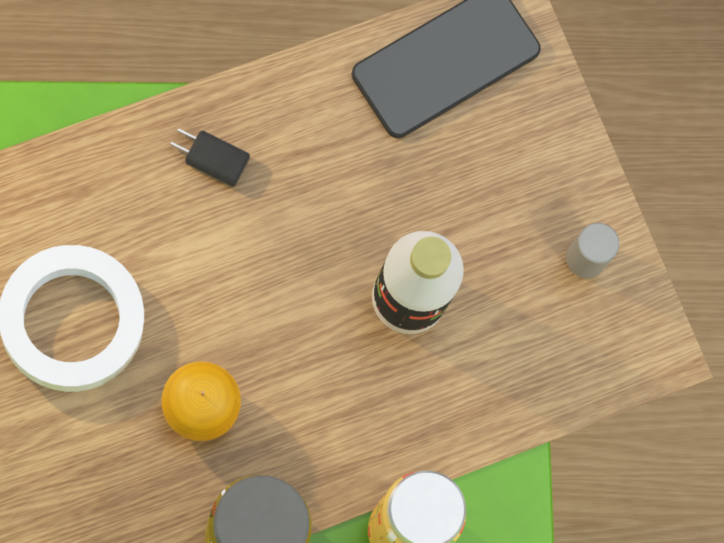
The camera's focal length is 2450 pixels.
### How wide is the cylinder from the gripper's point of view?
About 0.03 m.

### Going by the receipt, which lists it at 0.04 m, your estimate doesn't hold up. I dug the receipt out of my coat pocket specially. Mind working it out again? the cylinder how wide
0.04 m.

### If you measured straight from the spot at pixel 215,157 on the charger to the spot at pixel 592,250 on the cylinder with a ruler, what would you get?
About 0.38 m.

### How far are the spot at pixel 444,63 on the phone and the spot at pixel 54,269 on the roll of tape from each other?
About 0.45 m.

